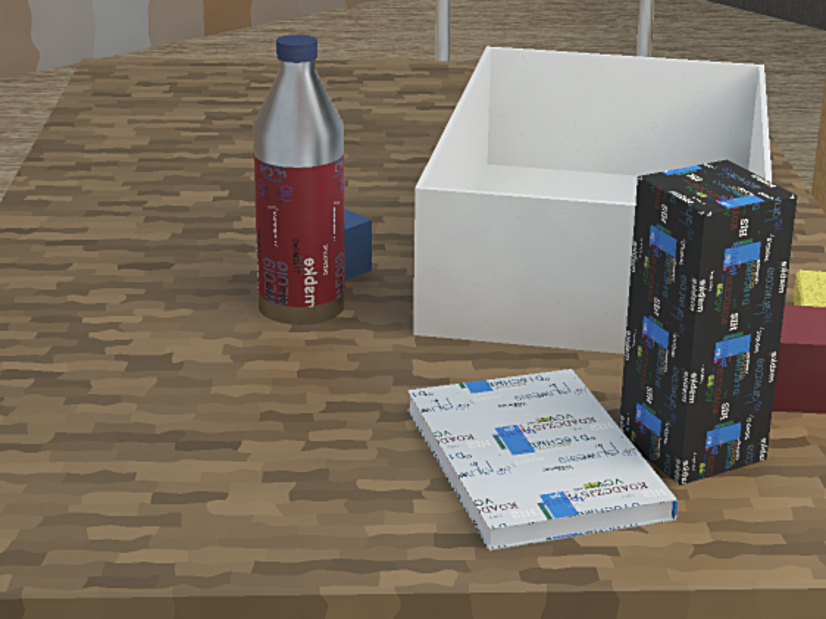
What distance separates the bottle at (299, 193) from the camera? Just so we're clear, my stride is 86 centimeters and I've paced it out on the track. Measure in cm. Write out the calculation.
True size ≈ 22.2 cm
Edge pixels: (296, 34), (301, 324)
Size in pixels = √((301 - 296)² + (324 - 34)²) = 290 px
Focal length ≈ 1600 px
Distance = focal length × true size / size in pixels = 1600 × 22.2 / 290 = 122.5 cm
